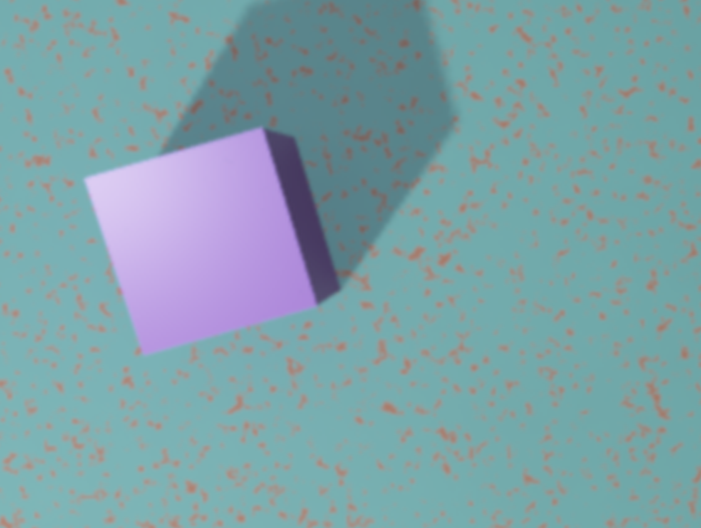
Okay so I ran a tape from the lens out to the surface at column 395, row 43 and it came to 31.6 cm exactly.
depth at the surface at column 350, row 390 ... 32.4 cm
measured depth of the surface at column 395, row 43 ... 31.6 cm
